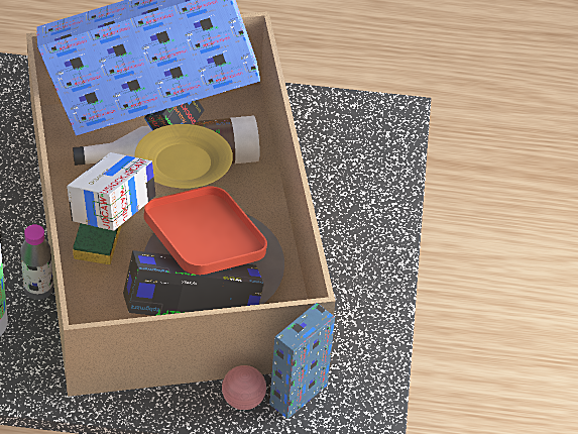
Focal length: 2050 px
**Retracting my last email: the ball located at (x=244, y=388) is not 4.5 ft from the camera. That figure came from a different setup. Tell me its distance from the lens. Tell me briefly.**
10 ft, roughly.

